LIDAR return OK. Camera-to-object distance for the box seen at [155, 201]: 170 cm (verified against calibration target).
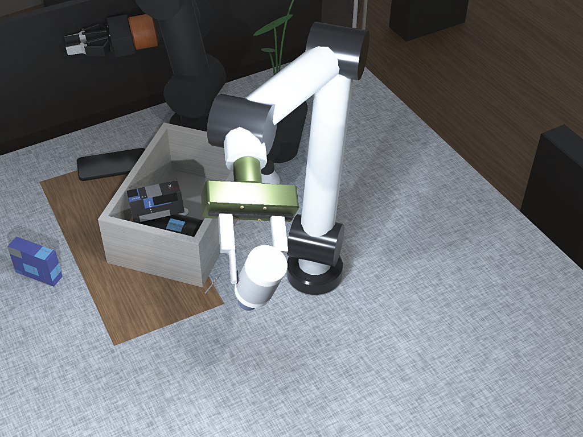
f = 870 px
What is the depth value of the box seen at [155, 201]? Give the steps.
Distance from the camera ≈ 170.0 cm (as stated)
So the depth is 170.0 cm.
